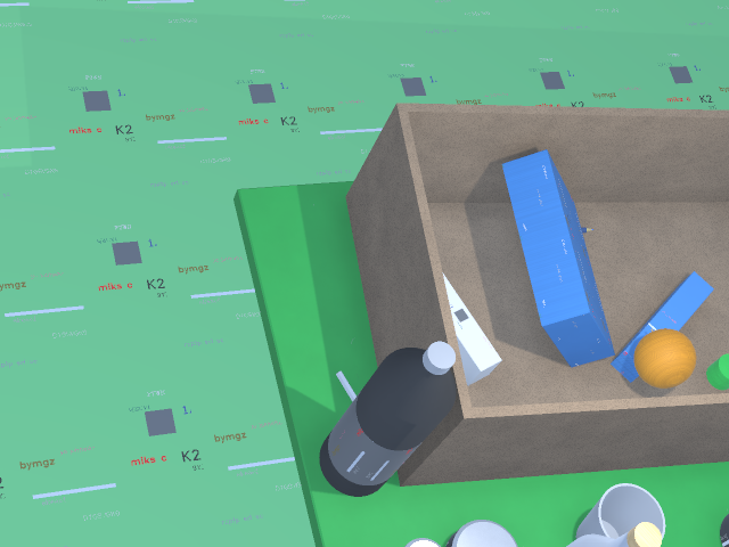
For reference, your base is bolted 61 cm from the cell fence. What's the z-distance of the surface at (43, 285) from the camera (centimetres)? approx. 253 cm
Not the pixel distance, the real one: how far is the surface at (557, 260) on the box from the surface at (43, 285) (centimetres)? approx. 119 cm
